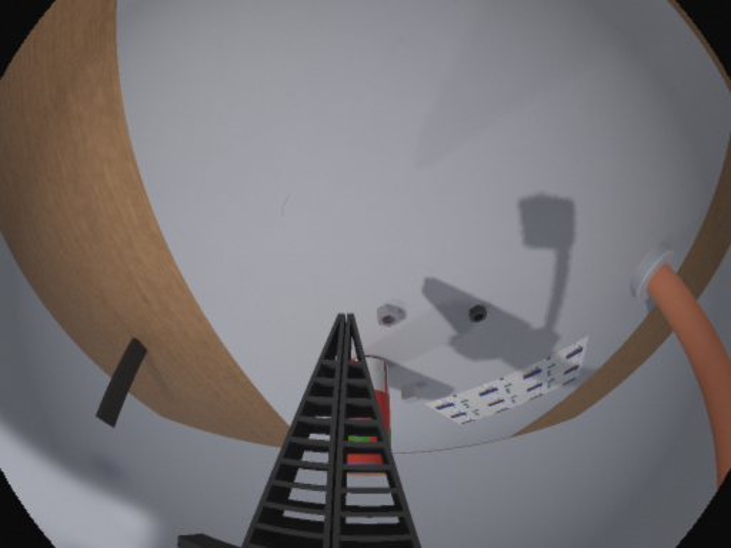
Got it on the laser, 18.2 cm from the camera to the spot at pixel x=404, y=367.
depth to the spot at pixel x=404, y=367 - 18.2 cm
